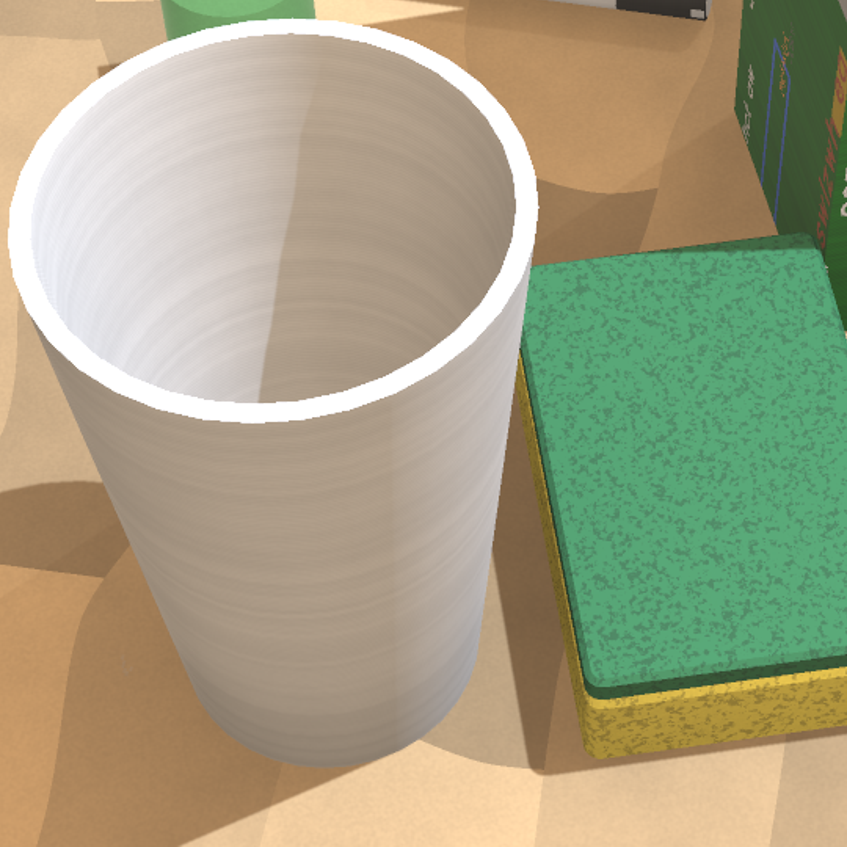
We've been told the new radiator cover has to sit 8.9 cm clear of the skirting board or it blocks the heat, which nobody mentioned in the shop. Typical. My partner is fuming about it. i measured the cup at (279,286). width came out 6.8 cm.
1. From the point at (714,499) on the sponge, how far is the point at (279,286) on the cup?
8.1 cm
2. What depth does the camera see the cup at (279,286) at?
39.9 cm
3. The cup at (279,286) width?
6.8 cm
